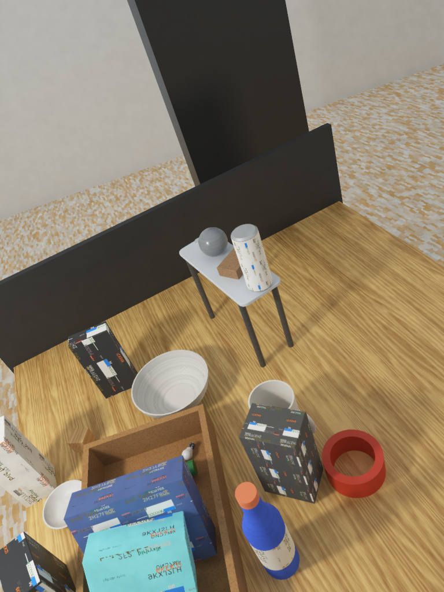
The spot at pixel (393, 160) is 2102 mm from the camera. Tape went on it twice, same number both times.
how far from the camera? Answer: 2102 mm
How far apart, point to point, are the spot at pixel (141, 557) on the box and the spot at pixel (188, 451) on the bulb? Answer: 205 mm
